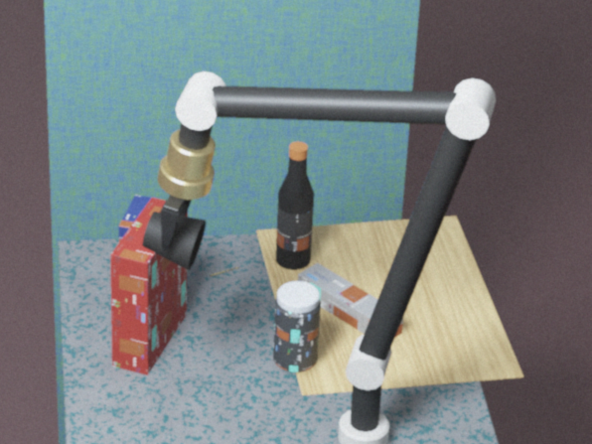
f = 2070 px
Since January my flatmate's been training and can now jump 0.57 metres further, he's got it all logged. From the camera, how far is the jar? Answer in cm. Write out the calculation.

True size ≈ 14.6 cm
Edge pixels: (294, 372), (299, 281)
Size in pixels = √((299 - 294)² + (372 - 281)²) = 91 px
Distance = focal length · true size / size in pixels = 2070 · 14.6 / 91 = 332.1 cm
